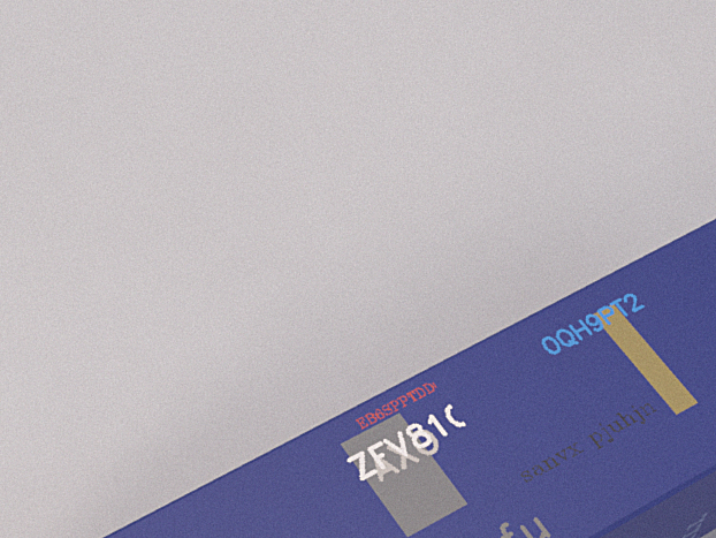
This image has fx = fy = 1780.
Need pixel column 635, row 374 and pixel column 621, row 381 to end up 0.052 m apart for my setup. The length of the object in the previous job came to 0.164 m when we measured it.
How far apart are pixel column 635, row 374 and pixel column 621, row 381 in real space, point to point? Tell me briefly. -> It comes to 0.003 m.
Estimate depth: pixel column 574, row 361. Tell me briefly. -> I'd estimate 0.326 m.
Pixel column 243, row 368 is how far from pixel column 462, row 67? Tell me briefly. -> Roughly 0.096 m.
